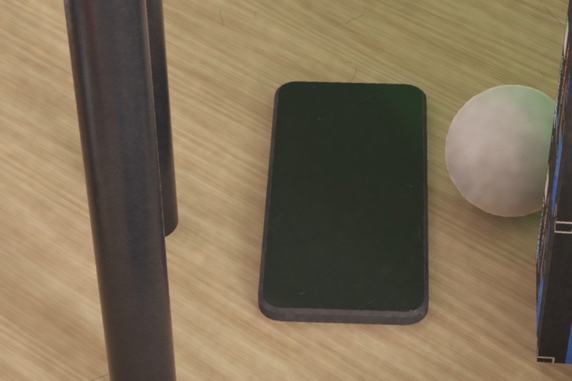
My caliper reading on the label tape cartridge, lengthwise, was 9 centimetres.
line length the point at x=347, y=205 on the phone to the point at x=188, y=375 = 11.1 centimetres
